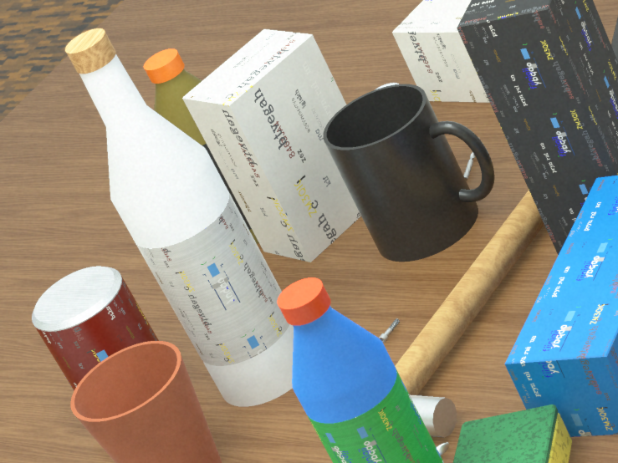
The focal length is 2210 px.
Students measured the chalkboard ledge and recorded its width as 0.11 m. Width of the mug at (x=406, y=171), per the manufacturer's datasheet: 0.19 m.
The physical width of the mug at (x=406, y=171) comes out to 0.19 m.
